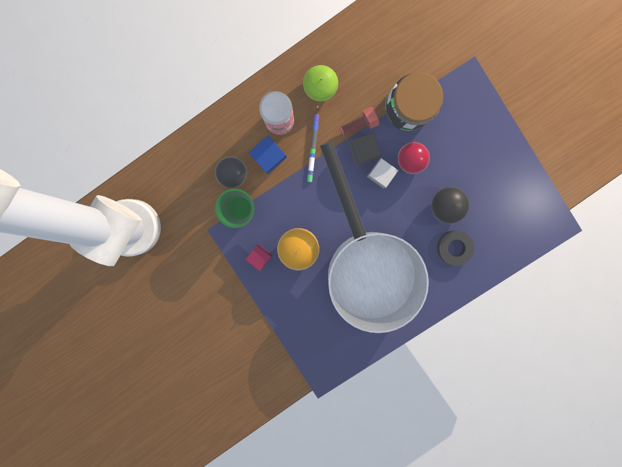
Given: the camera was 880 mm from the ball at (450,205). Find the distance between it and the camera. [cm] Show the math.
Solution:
Distance ≈ 88.0 cm (from the question)
Answer: 88.0 cm
